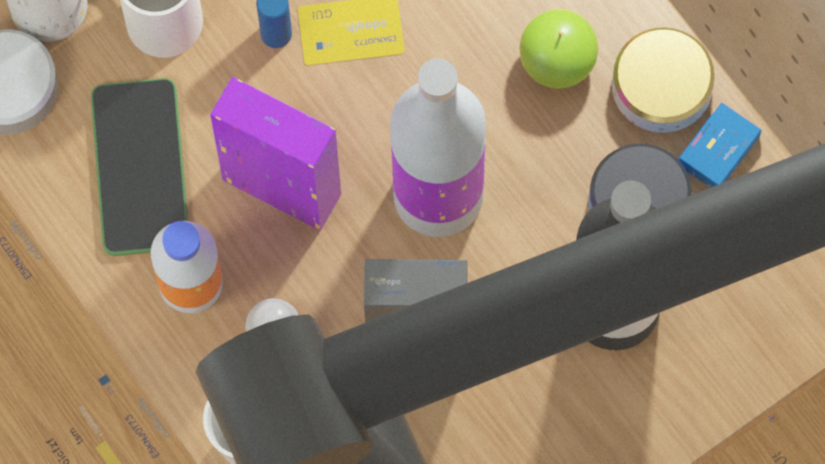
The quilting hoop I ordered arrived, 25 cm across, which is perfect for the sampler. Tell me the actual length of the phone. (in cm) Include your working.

Depth ≈ 320.2 cm
Edge pixels: (132, 81), (147, 253)
Apparent size = √((147 - 132)² + (253 - 81)²) = 173 px
Focal length ≈ 3790 px
Real size = depth · apparent size / focal length = 320.2 · 173 / 3790 = 14.6 cm
